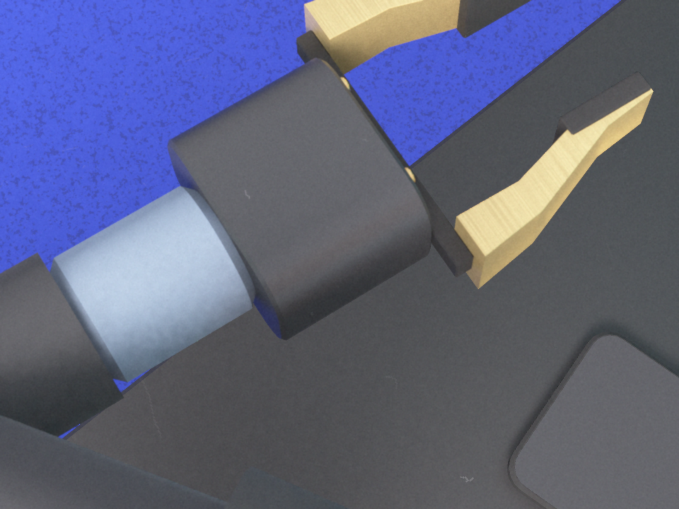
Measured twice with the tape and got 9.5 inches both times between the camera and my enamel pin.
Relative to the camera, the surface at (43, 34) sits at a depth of 56.1 inches.
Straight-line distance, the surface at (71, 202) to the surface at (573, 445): 34.9 inches.
